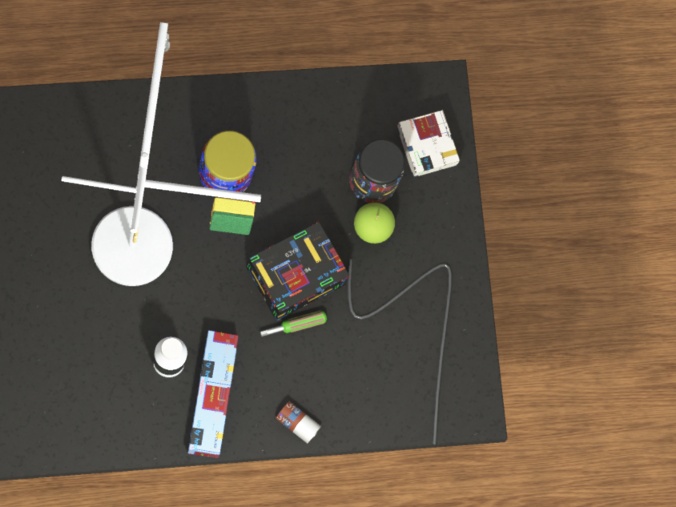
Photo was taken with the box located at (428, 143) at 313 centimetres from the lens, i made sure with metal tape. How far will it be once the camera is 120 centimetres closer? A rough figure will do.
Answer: 193 centimetres.
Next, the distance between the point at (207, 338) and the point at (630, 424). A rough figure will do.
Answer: Approx. 74 centimetres.
